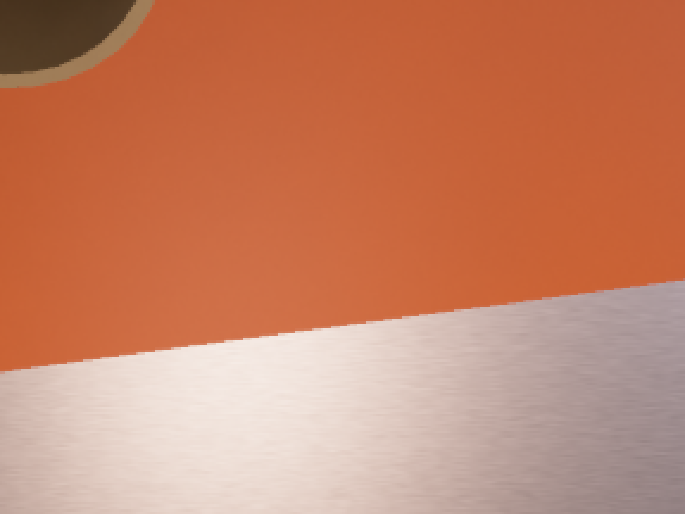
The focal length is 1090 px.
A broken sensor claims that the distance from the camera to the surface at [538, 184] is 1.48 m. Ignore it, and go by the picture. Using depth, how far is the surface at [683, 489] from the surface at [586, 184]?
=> approx. 0.14 m
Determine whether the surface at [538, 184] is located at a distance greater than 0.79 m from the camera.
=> no
